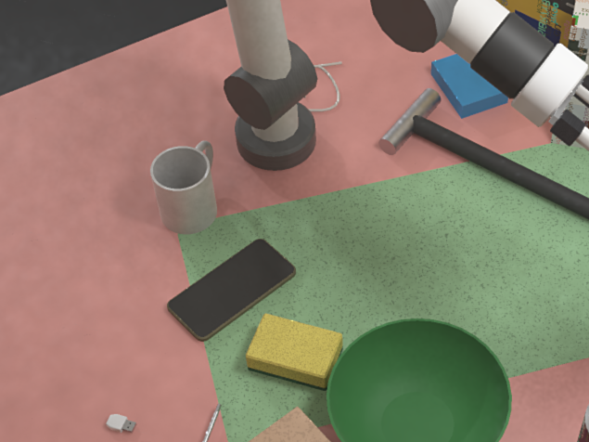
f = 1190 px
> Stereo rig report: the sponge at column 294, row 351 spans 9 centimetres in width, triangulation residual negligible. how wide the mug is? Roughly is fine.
9 centimetres
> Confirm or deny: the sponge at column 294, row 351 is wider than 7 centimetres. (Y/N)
Y
